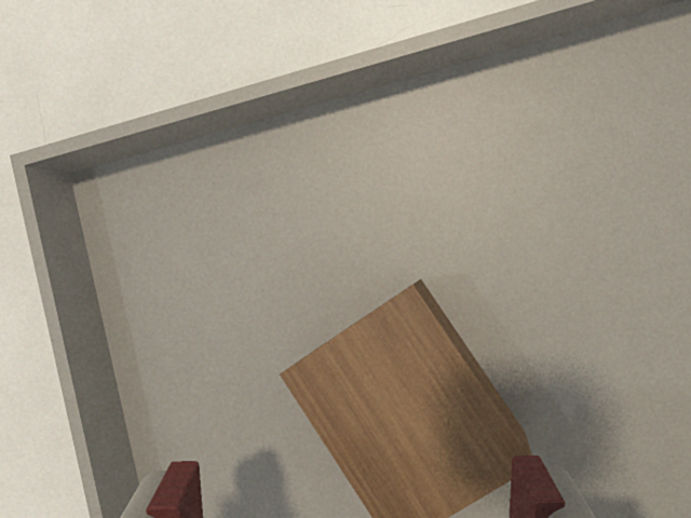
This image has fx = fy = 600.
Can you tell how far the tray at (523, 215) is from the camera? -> Roughly 187 mm from the viewpoint.
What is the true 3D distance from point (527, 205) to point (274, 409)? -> About 107 mm apart.
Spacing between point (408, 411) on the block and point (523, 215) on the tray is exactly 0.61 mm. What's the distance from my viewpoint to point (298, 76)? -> Approximately 177 mm.
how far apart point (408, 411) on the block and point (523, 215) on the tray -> I think there's been a mix-up: it looks like 71 mm, not 0.61 mm.
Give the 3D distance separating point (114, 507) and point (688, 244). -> Approximately 199 mm.
